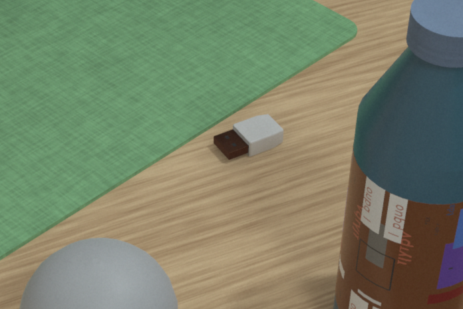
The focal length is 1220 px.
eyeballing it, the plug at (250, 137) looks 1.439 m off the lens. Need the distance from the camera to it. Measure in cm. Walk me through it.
True size ≈ 1.8 cm
Edge pixels: (242, 121), (255, 154)
Size in pixels = √((255 − 242)² + (154 − 121)²) = 35 px
Distance = focal length × true size ÷ size in pixels = 1220 × 1.8 ÷ 35 = 62.7 cm
